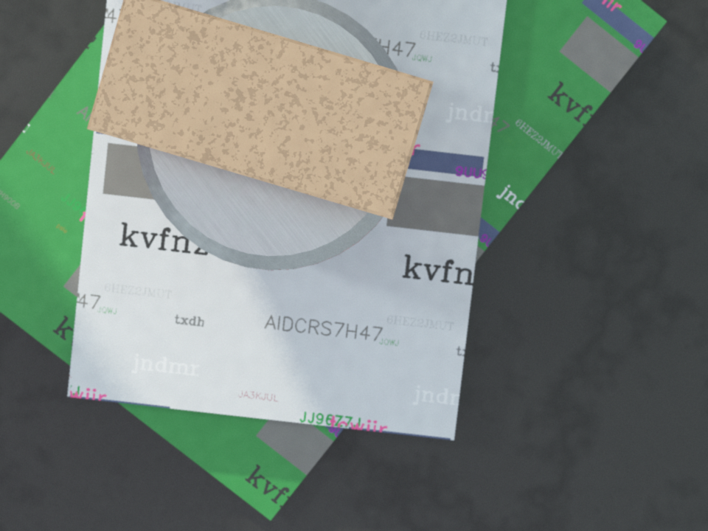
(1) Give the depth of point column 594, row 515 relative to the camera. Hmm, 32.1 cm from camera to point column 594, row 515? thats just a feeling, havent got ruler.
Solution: Approximately 46 cm.
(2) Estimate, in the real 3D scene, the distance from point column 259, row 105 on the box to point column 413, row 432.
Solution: roughly 18.3 cm
